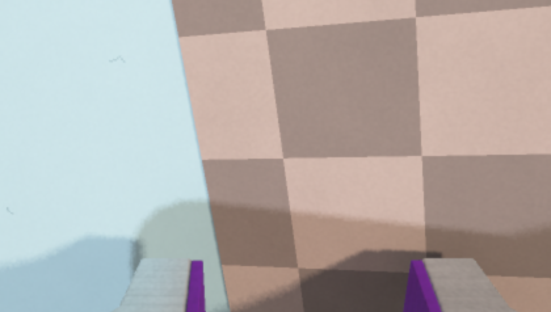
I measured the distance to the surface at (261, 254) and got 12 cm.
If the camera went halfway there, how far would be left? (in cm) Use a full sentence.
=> That comes to 6 cm.
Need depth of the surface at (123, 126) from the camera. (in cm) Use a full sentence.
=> The surface at (123, 126) has a depth from the camera of 11.4 cm.
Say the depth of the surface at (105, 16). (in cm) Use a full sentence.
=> The depth at the surface at (105, 16) is 10.5 cm.
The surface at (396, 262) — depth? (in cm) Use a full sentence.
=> Relative to the camera, the surface at (396, 262) sits at a depth of 11.4 cm.
